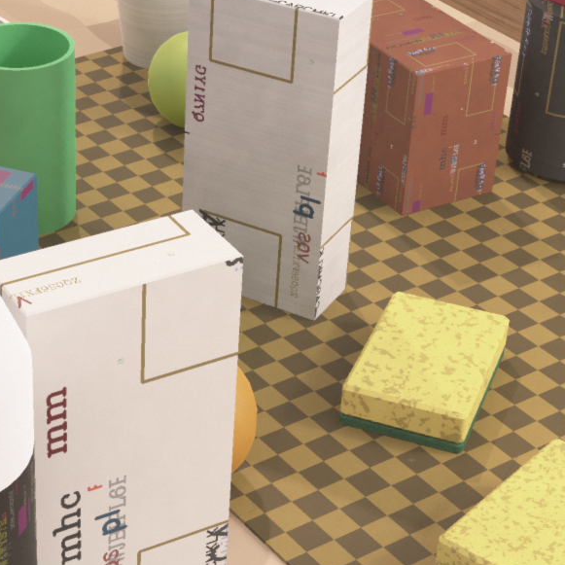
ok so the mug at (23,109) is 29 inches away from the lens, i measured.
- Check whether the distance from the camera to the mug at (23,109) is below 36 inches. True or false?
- True.
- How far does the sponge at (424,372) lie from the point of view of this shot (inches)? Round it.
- 26 inches.
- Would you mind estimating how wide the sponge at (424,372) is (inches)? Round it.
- 2 inches.
